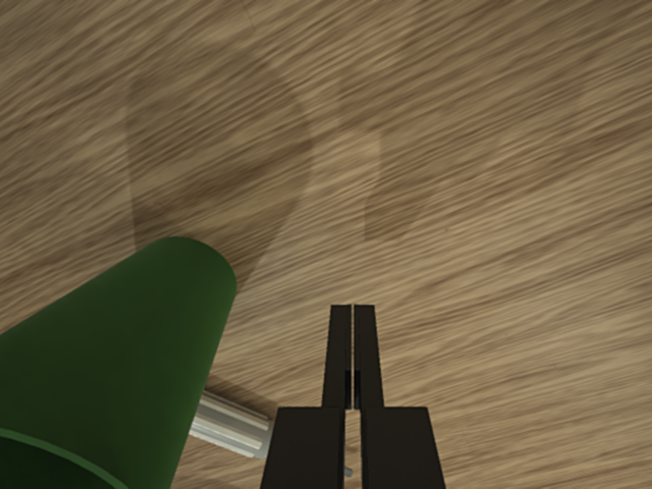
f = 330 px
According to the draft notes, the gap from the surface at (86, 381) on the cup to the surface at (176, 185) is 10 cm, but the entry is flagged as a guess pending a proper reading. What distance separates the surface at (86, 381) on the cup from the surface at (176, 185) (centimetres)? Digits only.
9.3
